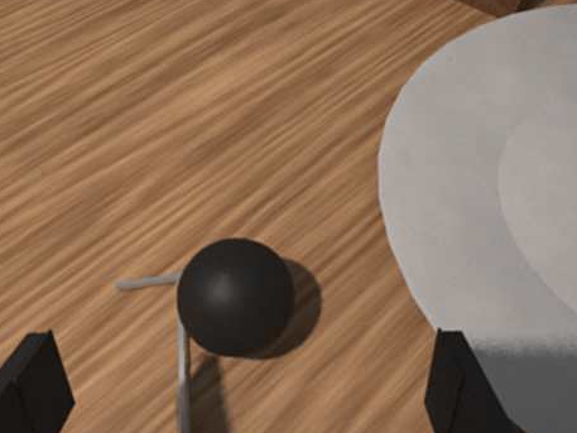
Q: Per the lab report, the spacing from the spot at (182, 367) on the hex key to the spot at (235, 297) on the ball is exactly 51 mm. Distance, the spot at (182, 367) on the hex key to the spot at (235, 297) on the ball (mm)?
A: 51 mm
